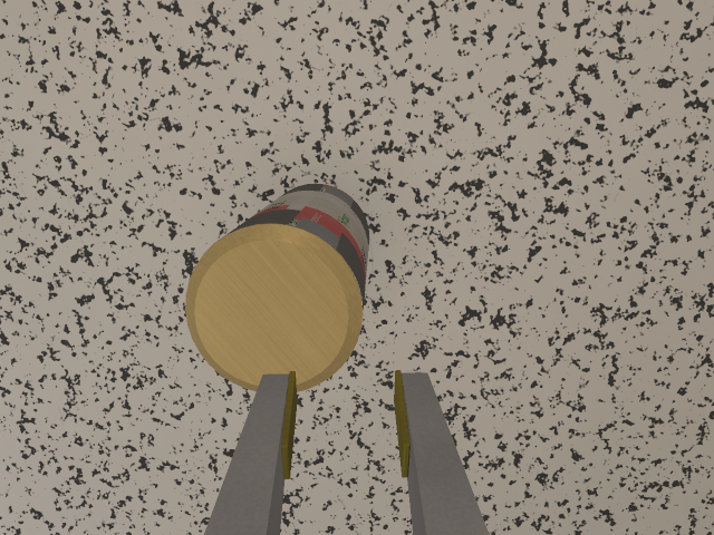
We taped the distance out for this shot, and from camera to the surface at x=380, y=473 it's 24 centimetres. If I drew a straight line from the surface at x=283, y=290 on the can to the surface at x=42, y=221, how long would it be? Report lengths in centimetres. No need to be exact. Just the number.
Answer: 14
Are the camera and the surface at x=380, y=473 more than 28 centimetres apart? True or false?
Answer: False
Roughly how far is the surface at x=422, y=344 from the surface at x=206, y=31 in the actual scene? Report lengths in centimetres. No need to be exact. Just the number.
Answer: 14
